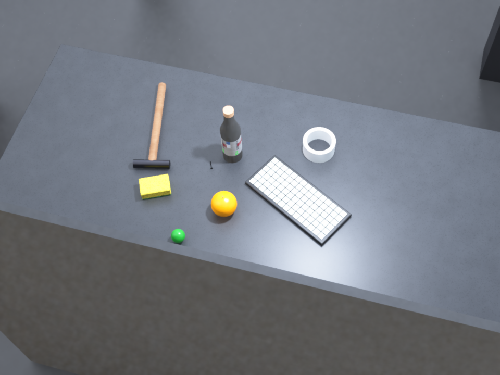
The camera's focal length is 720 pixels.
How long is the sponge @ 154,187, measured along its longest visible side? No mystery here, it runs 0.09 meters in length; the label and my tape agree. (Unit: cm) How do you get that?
Real span: about 9.0 cm (as stated)
No estimate is needed, so the answer is 9.0 cm.
